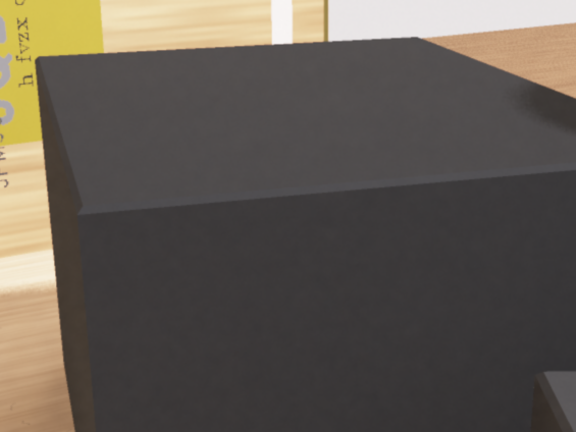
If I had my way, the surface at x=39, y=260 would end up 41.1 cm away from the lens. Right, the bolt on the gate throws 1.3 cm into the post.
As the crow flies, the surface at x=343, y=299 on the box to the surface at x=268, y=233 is 1.4 cm.
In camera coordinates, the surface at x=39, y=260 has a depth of 31.5 cm.
